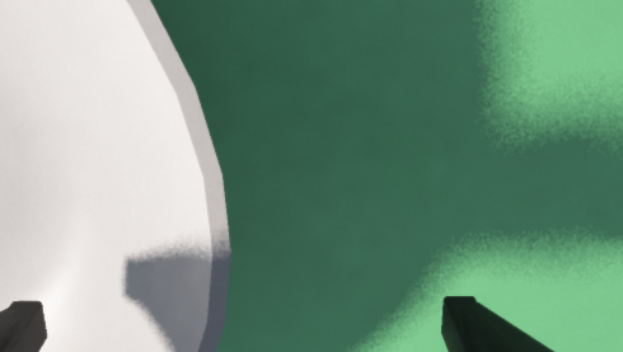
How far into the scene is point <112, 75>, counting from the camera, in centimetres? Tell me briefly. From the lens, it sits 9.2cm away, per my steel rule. The camera is separated from point <112, 75> by 9.2cm.
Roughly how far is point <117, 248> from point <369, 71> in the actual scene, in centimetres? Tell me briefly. The straight-line distance between point <117, 248> and point <369, 71> is 5.5cm.
